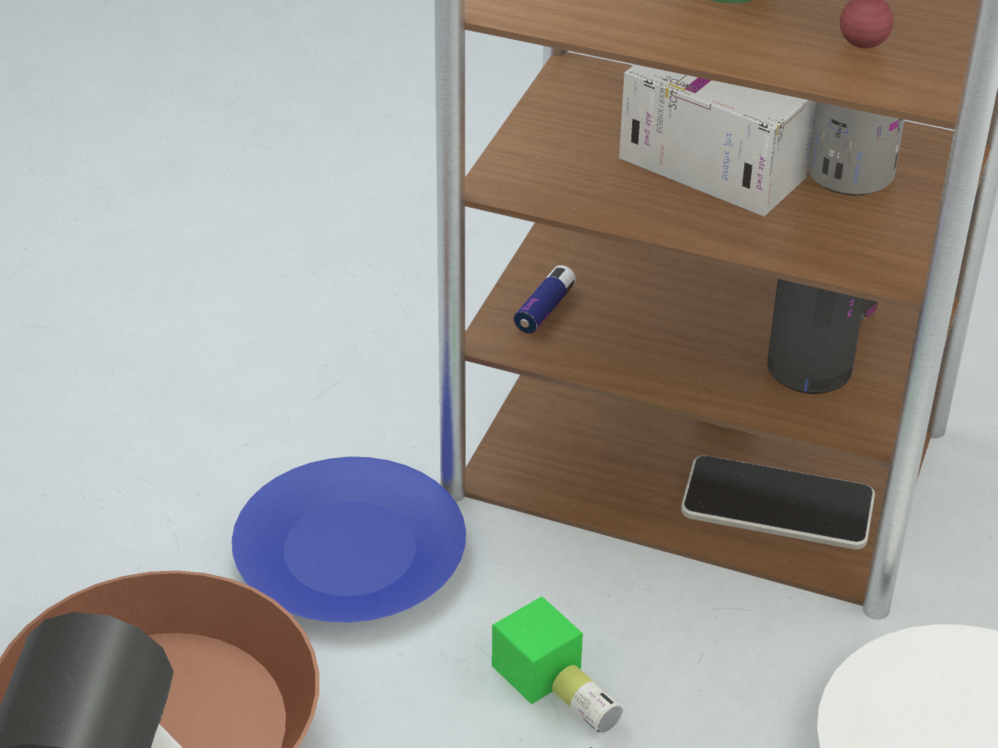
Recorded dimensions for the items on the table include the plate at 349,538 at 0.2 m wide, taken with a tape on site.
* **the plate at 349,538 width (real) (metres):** 0.2
